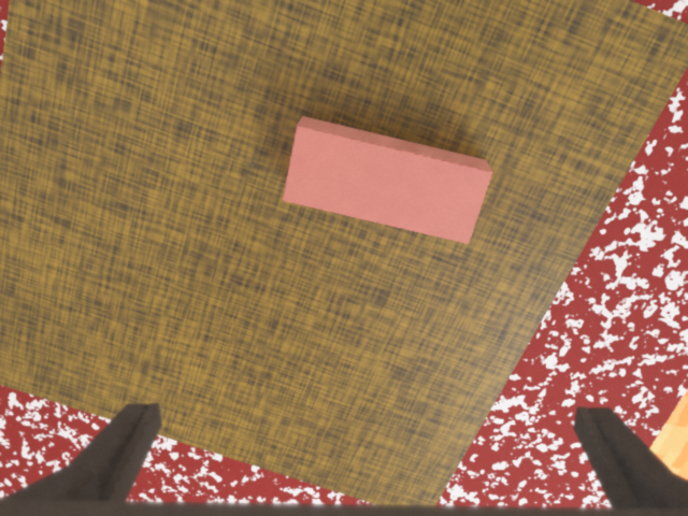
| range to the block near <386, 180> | 28 centimeters |
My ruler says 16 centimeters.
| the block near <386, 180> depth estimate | 16 centimeters |
